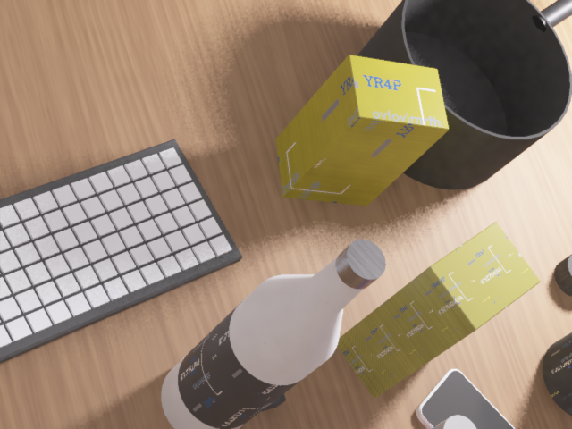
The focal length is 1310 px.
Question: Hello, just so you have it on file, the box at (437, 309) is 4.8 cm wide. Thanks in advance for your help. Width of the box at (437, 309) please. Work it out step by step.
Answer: True size = 4.8 cm (given)
Answer: 4.8 cm
